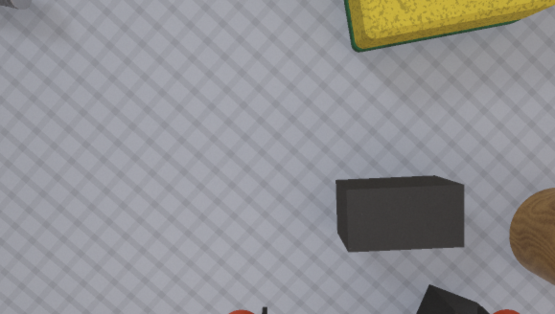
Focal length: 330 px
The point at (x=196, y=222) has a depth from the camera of 5.8 inches.
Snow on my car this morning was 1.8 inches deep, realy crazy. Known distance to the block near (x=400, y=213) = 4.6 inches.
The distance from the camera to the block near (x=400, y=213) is 4.6 inches.
